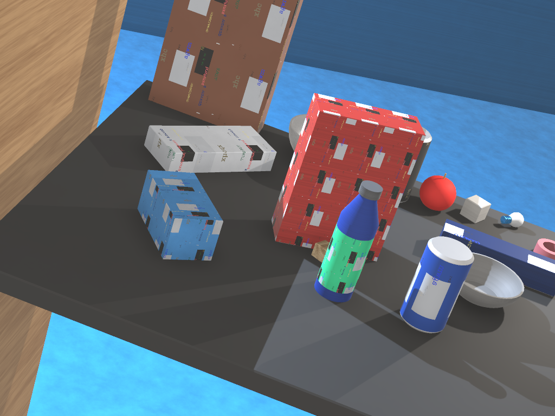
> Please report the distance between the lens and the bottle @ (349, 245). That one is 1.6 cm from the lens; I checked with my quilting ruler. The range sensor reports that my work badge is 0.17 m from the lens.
I think there's been a mix-up: it looks like 1.55 m, not 1.6 cm.
